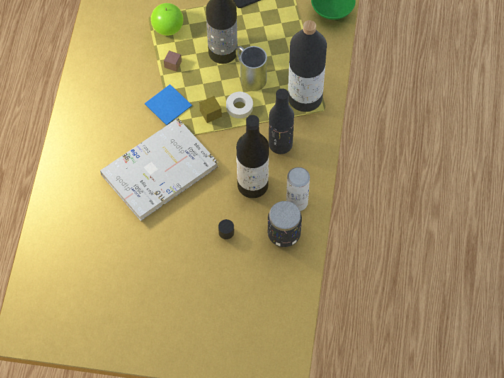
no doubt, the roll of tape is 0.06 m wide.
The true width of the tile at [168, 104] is 0.08 m.
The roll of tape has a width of 0.06 m.
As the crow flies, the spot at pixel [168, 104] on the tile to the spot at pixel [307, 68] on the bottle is 0.36 m.
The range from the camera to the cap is 2.77 m.
